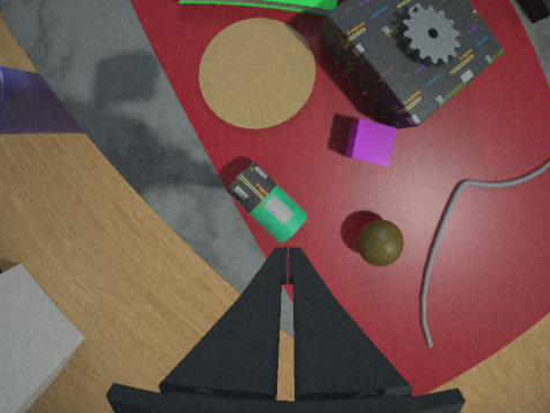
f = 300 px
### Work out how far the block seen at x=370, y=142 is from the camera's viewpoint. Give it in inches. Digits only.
8.5

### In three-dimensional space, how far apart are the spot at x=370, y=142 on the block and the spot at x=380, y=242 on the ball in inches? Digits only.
3

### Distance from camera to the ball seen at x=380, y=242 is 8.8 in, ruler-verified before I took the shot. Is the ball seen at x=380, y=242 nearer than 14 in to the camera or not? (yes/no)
yes

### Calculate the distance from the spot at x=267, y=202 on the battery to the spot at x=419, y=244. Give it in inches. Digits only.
5.9

